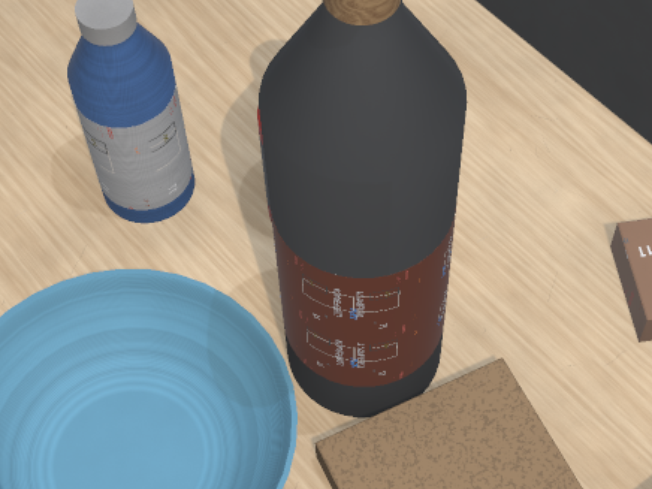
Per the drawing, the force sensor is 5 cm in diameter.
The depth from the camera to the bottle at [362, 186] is 54 cm.
